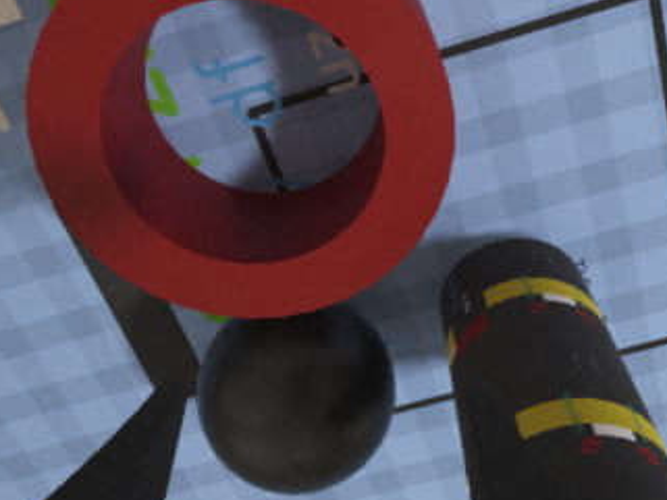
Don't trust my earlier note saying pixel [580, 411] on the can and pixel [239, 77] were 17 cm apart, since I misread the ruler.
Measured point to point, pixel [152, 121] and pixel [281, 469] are 11.7 cm apart.
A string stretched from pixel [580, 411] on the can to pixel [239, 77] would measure 14.4 cm.
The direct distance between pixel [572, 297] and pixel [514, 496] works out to 14.7 cm.
